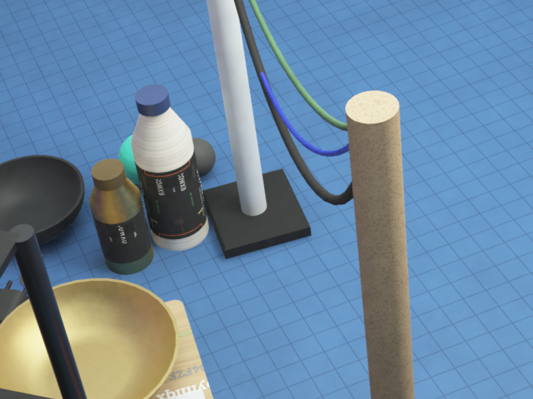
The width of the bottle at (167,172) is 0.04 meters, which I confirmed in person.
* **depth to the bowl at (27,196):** 0.98 meters.
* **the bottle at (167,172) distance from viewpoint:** 0.87 meters.
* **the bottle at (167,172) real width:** 0.04 meters.
